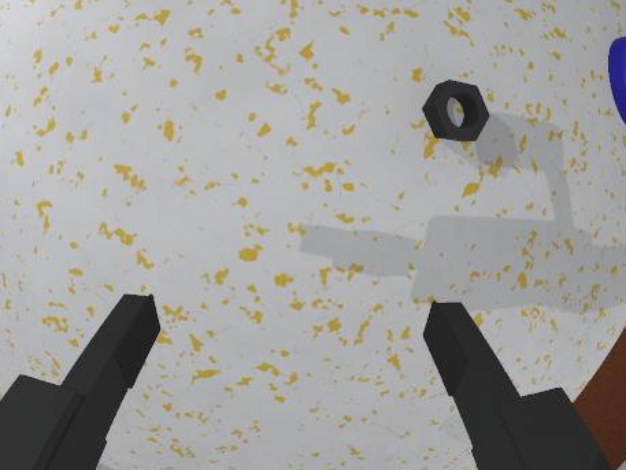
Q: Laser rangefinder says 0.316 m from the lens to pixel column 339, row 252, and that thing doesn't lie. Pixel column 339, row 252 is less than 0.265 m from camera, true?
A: no
